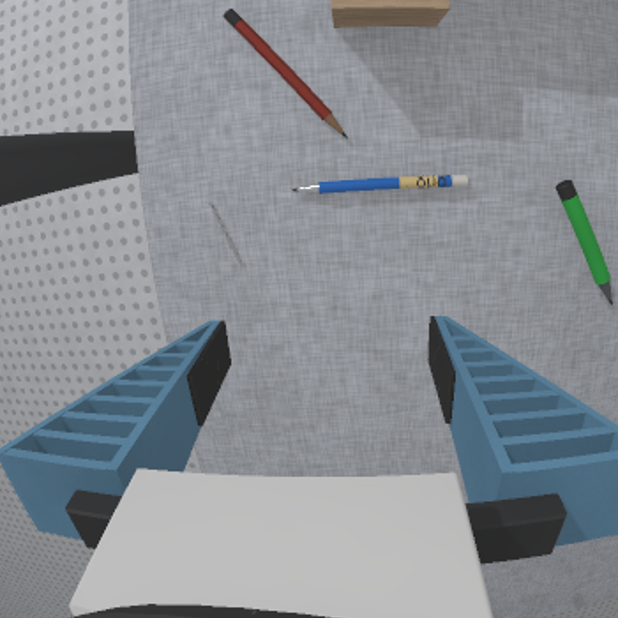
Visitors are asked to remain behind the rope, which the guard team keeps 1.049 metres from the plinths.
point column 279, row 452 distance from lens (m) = 0.463
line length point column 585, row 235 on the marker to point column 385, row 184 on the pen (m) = 0.179
